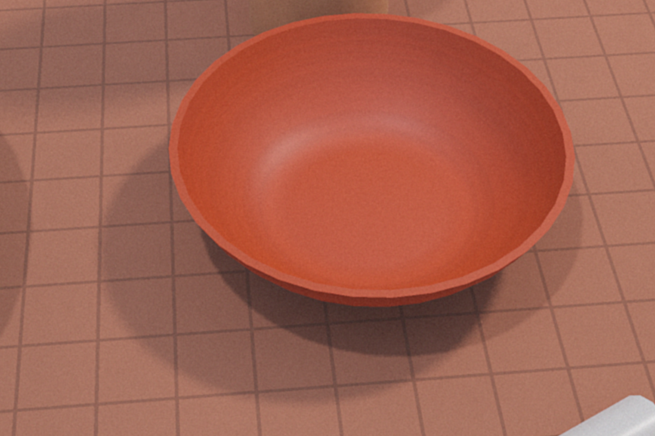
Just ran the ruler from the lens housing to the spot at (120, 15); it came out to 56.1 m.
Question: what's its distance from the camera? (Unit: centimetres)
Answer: It looks closer to 56.1cm, so I'd double-check that 56.1 m.

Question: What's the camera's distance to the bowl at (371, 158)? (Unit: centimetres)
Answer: about 49.8cm

